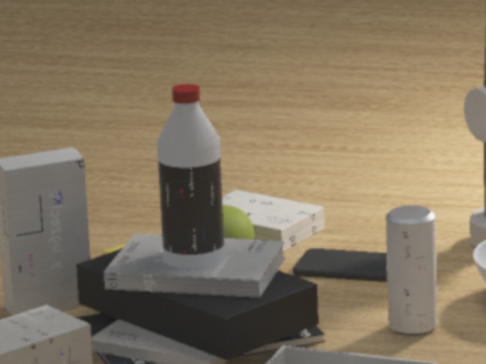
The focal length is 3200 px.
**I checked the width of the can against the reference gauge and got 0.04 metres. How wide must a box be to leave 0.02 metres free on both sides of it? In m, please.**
0.08

